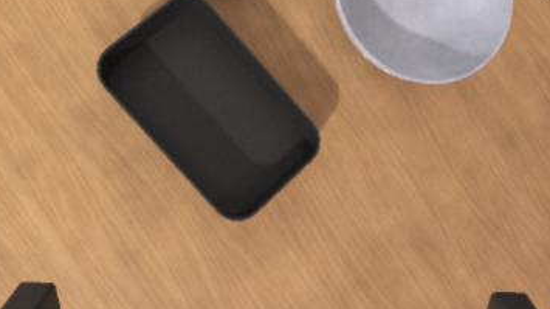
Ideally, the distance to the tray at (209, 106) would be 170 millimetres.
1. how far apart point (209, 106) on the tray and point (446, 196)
Around 266 millimetres
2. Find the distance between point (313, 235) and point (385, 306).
Around 104 millimetres
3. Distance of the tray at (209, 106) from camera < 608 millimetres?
Yep
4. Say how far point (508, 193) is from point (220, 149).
Around 318 millimetres
